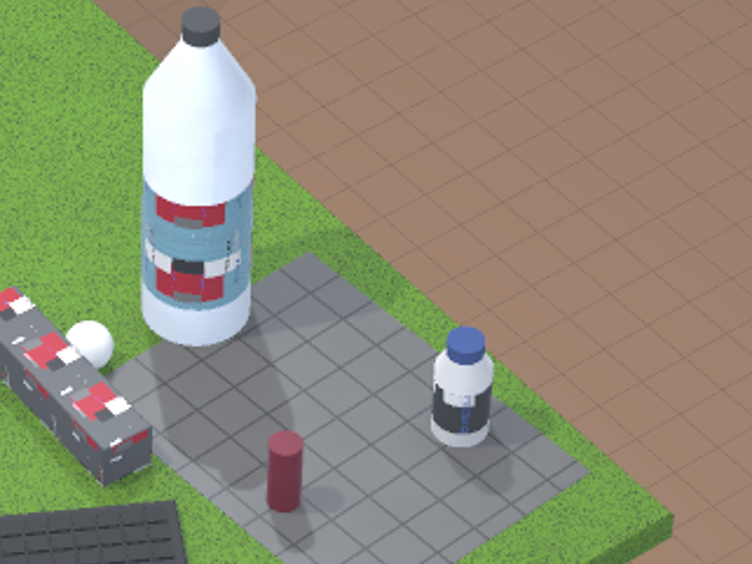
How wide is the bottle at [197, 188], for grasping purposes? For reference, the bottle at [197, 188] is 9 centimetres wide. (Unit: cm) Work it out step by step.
Real size = 9.0 cm (given)
So the width is 9.0 cm.
